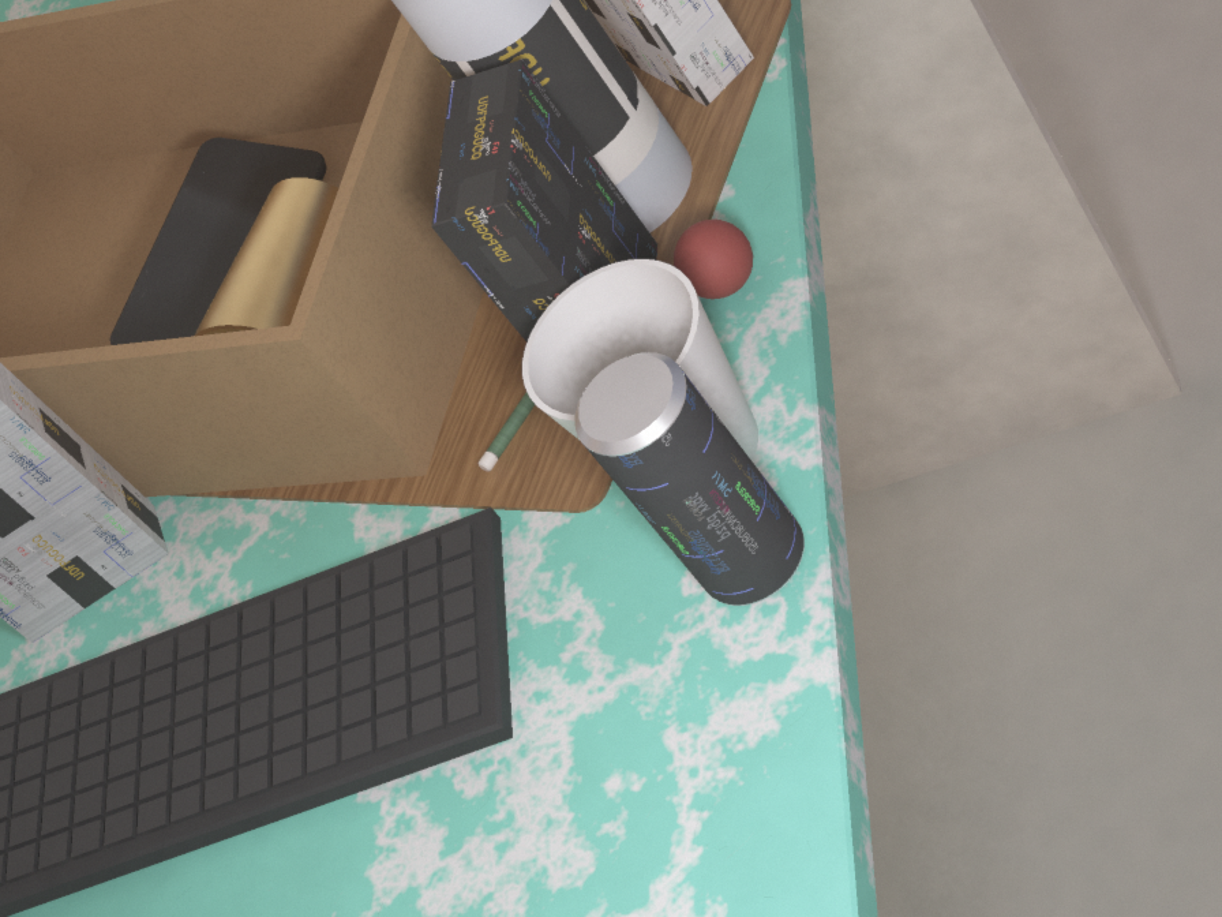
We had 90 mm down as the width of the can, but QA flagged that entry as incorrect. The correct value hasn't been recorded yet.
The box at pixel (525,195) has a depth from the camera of 1252 mm.
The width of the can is 52 mm.
